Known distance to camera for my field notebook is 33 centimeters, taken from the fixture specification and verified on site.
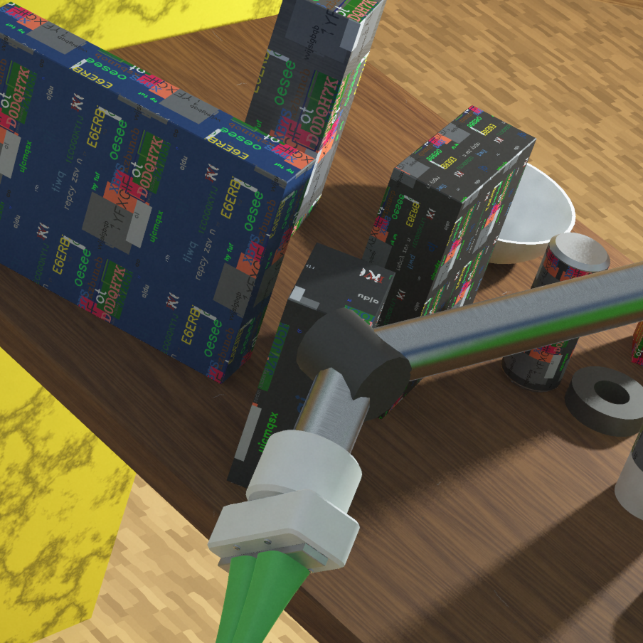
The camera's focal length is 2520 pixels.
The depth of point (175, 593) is 315 centimeters.
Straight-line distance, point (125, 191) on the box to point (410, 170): 22 centimeters.
